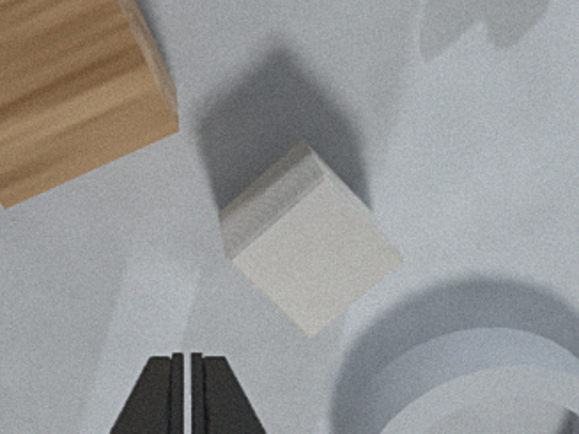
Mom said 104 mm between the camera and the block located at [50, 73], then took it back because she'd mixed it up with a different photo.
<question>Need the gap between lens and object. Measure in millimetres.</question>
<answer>178 mm</answer>
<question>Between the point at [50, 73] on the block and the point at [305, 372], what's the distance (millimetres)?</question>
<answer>148 mm</answer>
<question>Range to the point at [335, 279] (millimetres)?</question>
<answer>224 mm</answer>
